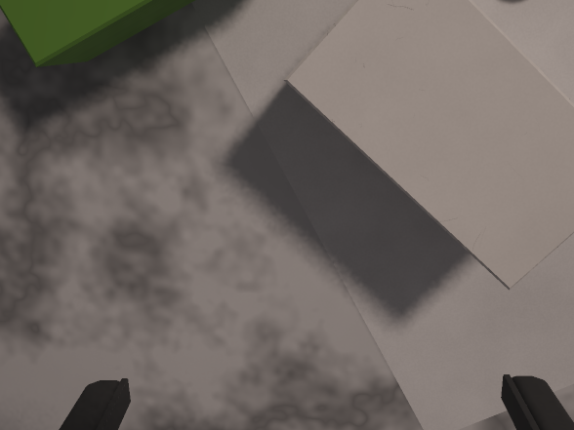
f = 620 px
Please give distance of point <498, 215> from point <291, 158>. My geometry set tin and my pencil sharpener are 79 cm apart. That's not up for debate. I'd say 8.7 cm.
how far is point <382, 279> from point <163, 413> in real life About 11.8 cm.
